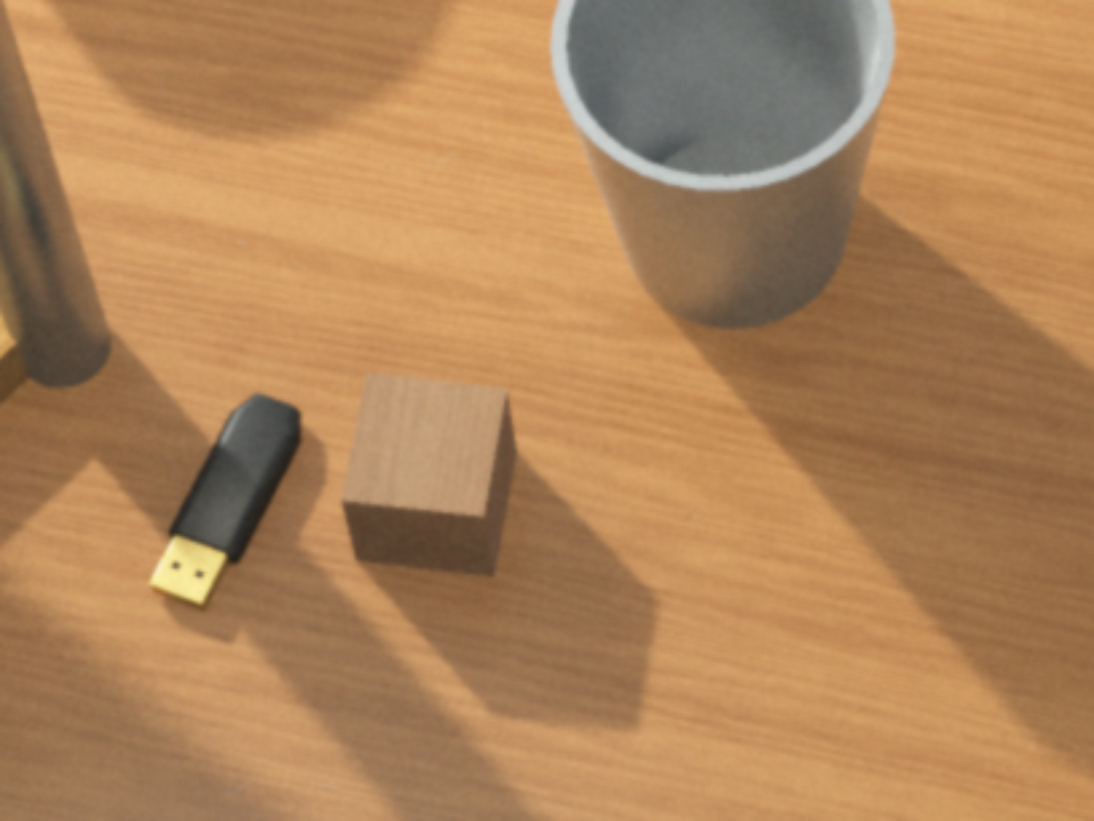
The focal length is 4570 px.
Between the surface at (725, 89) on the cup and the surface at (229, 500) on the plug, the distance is 13.7 cm.
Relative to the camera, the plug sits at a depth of 94.6 cm.
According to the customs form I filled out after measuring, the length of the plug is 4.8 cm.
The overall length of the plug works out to 4.8 cm.
